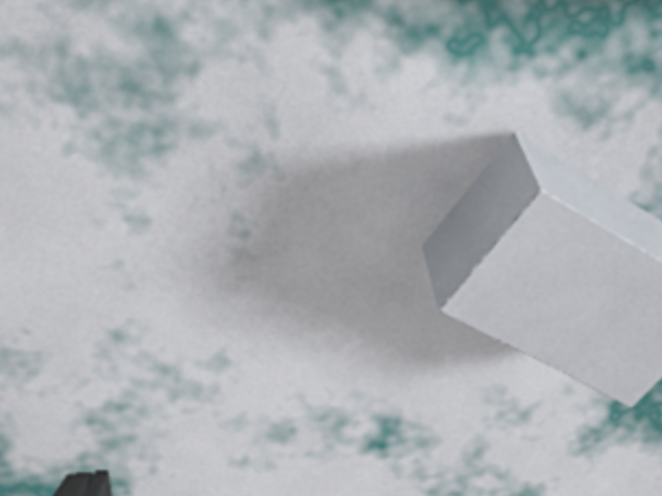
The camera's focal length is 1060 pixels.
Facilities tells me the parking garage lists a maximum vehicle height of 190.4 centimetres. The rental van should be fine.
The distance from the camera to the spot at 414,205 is 22.3 centimetres.
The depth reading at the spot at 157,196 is 21.8 centimetres.
